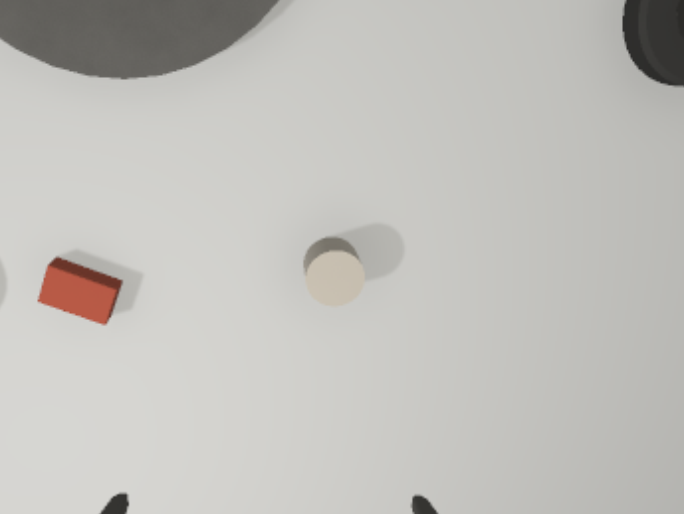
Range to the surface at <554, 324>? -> About 460 millimeters
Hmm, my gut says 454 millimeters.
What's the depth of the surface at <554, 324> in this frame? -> About 460 millimeters
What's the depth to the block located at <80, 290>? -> About 394 millimeters
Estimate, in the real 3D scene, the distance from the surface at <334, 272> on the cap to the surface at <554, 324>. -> About 174 millimeters
